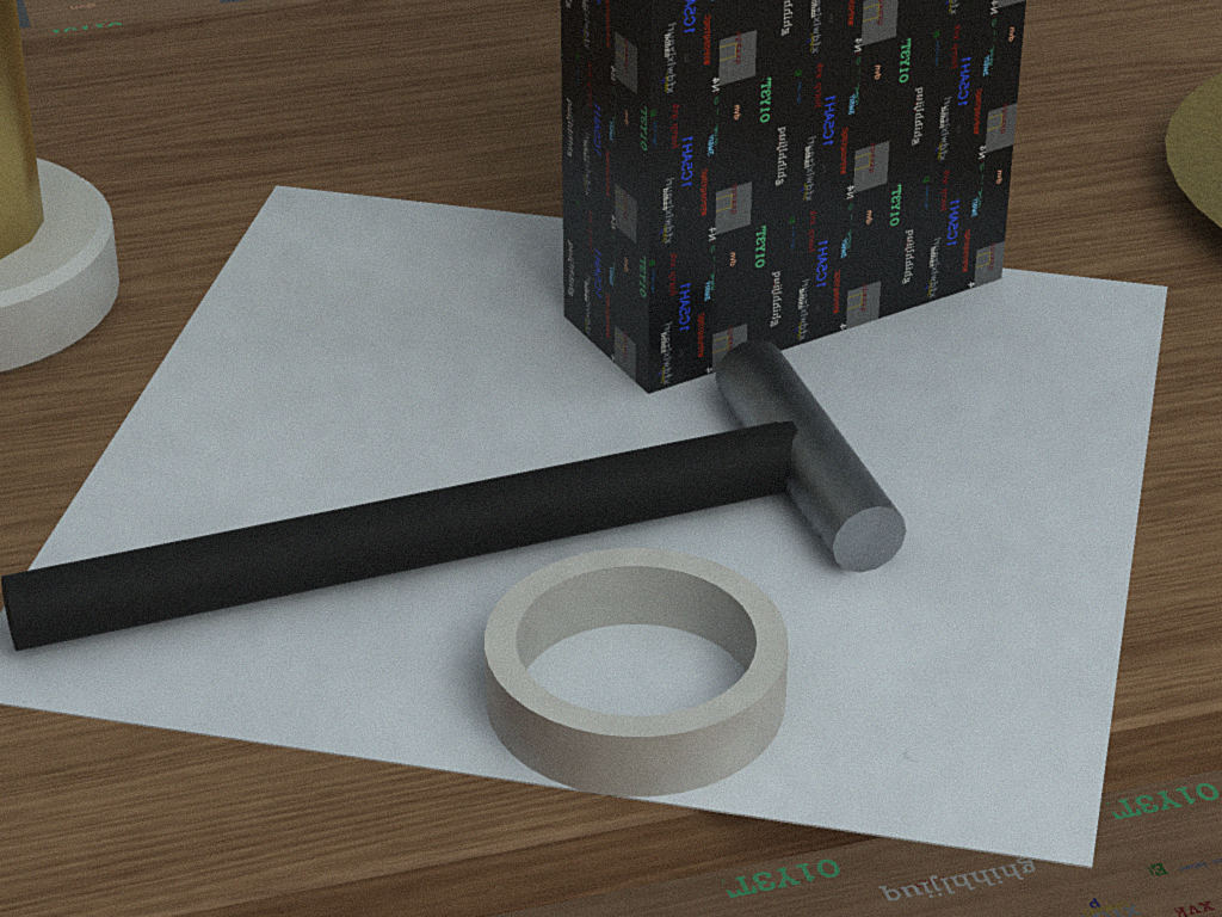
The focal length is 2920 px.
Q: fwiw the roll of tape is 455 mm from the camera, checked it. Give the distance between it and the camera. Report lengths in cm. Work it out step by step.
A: Depth ≈ 45.5 cm (from the question)
No estimate is needed, so the answer is 45.5 cm.
